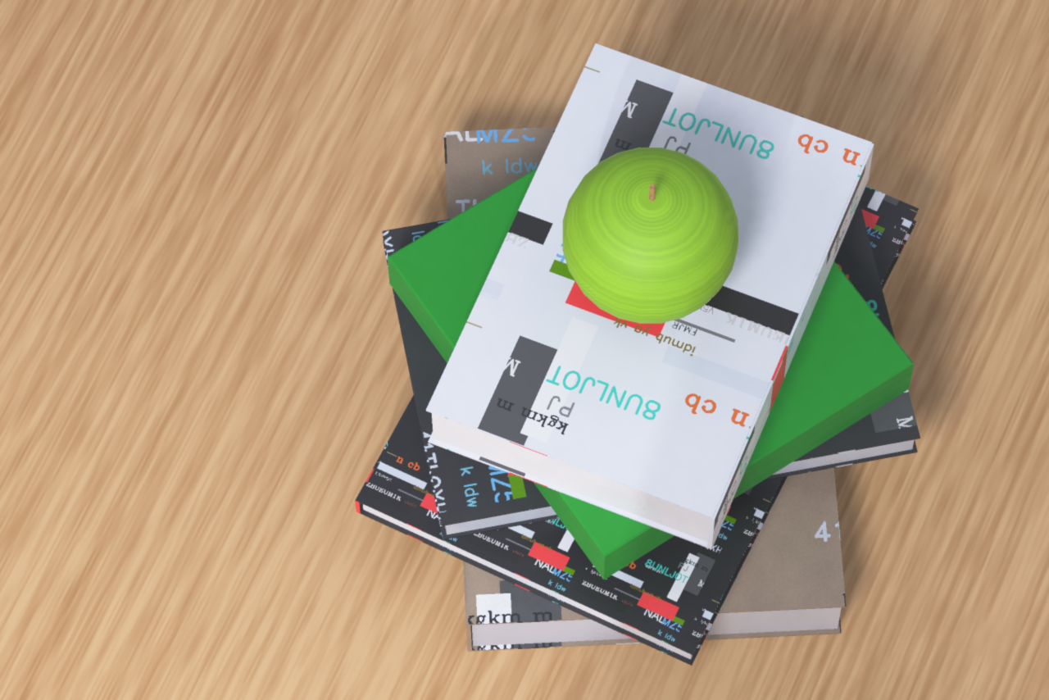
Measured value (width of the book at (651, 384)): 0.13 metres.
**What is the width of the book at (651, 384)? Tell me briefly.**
Edge to edge, the book at (651, 384) spans 0.13 metres.

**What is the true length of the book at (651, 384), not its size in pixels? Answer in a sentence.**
The true length of the book at (651, 384), not its pixel size, is 0.19 metres.

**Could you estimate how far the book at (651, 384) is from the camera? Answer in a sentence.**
The camera sees the book at (651, 384) at a depth of 1.68 metres.

